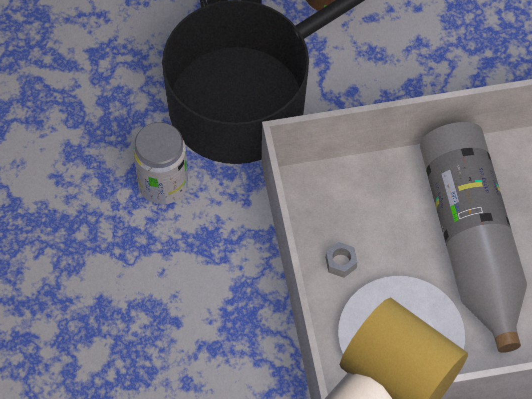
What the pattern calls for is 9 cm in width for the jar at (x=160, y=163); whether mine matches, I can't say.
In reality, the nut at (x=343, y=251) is 4 cm wide.
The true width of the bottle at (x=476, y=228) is 9 cm.
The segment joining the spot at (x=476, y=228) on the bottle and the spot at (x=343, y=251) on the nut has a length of 18 cm.
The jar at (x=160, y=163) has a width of 7 cm.
